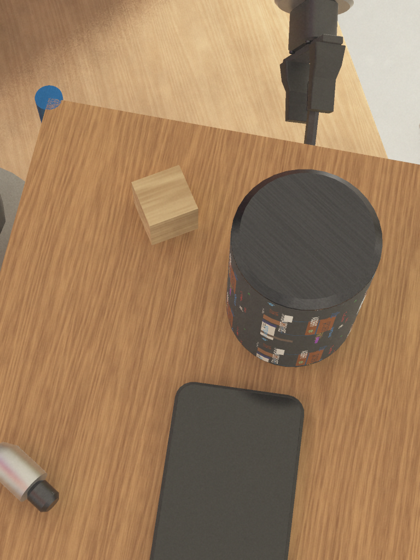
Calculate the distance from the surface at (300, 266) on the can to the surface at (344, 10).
43.8 cm
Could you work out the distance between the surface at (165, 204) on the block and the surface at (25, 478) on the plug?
16.9 cm
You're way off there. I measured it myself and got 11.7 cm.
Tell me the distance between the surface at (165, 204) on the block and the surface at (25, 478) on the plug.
11.7 cm
